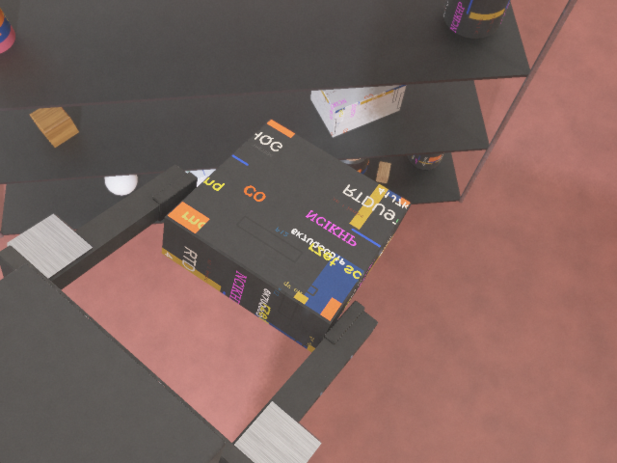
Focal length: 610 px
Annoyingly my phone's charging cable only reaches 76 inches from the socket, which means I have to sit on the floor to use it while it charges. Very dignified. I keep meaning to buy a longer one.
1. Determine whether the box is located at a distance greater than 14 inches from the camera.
Nope.
